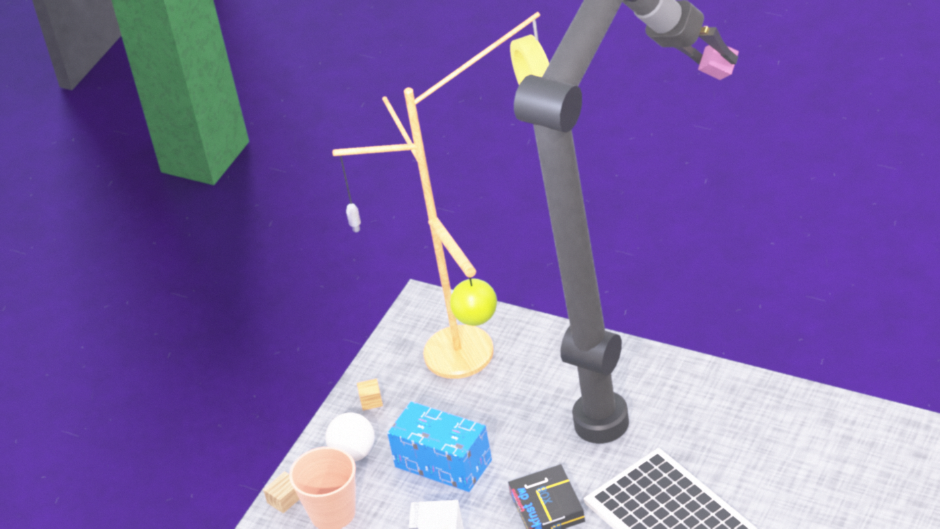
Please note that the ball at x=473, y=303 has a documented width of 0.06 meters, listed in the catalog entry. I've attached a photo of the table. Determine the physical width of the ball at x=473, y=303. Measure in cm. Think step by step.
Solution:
Real size ≈ 6.0 cm, as given
So the width is 6.0 cm.
